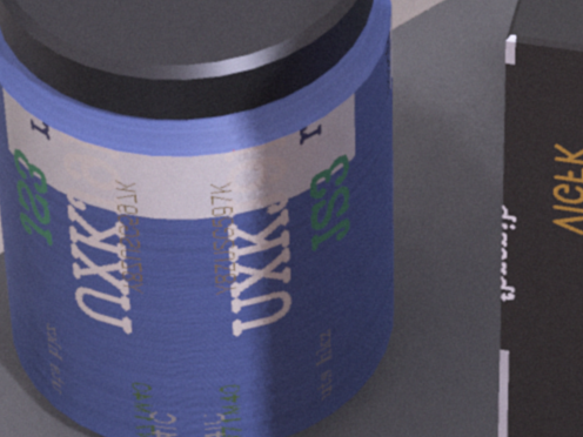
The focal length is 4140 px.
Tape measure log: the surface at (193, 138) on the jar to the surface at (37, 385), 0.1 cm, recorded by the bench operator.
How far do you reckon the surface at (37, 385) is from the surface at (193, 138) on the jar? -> Roughly 0.1 m. The 0.1 cm figure must have the wrong number or unit.
